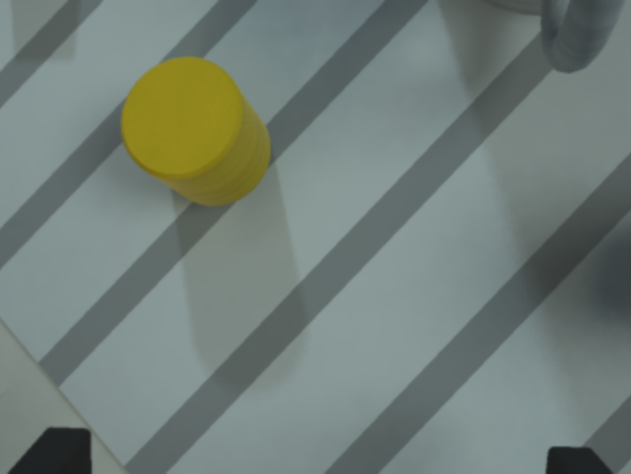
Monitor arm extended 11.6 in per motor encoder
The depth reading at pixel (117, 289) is 7.9 in.
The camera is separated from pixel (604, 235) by 7 in.
